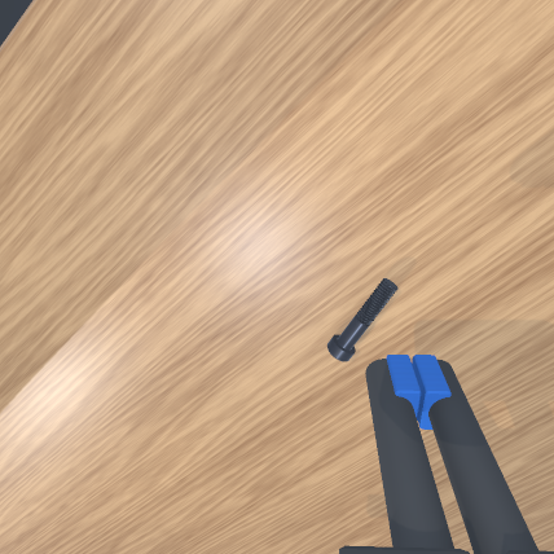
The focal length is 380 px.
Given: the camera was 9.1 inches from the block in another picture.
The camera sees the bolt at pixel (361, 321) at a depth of 6 inches.
